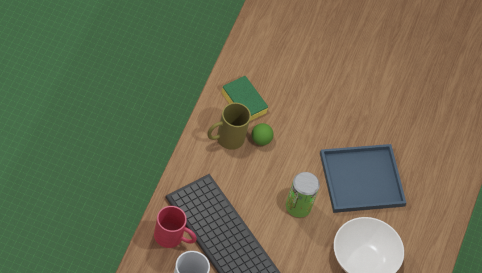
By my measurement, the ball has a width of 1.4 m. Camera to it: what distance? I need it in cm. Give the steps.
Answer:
1.4 m can't be right, so I'll go by the picture.
True span ≈ 5.5 cm
Edge pixels: (254, 126), (270, 141)
Span in pixels = √((270 - 254)² + (141 - 126)²) = 22 px
Focal length ≈ 1570 px
Distance from the camera = focal length · true span / span in pixels = 1570 · 5.5 / 22 = 392.5 cm
